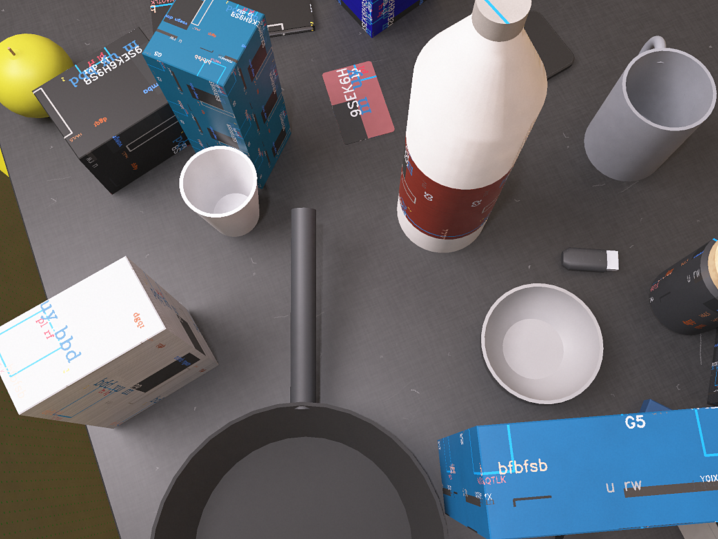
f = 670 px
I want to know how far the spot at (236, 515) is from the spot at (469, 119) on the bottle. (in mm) 388 millimetres
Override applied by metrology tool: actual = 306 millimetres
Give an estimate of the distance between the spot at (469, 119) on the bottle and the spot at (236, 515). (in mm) 306 millimetres
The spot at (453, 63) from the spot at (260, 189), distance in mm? 246 millimetres
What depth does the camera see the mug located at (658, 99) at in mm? 513 millimetres
